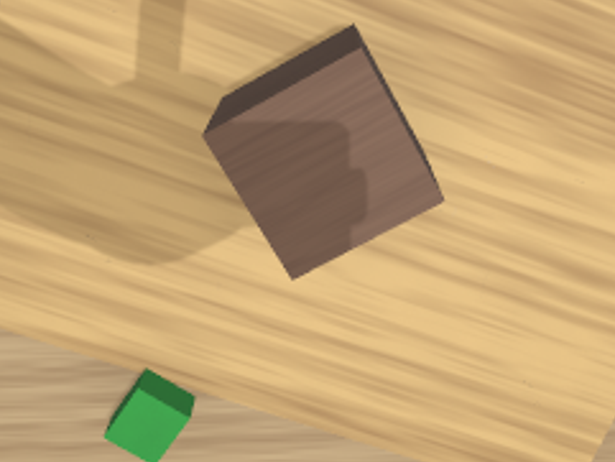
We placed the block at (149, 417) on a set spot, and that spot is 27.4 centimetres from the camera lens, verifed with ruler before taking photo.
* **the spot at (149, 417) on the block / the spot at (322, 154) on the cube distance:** 11.4 centimetres
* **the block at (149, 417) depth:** 27.4 centimetres
